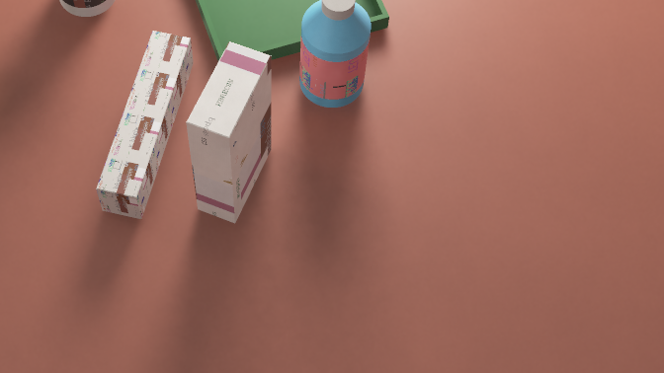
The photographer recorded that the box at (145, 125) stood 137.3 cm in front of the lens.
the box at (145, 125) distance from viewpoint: 137.3 cm
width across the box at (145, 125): 6.2 cm
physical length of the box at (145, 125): 24.8 cm
